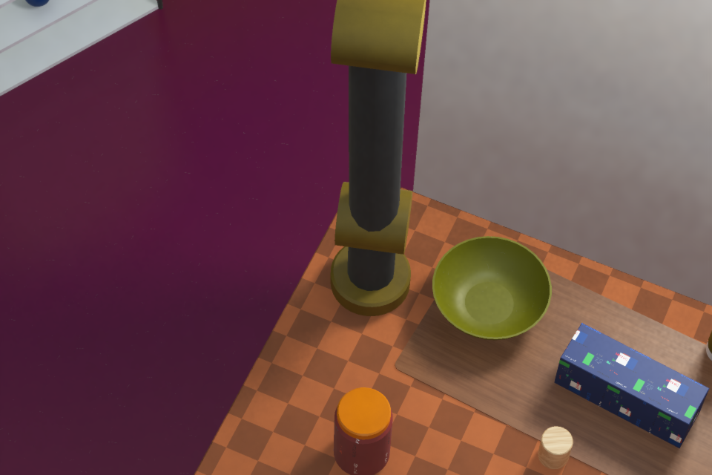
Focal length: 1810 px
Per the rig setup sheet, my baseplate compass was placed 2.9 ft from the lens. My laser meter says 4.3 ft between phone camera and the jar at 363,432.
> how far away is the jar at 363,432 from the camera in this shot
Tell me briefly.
The z-distance from the camera to the jar at 363,432 is 4.3 ft.
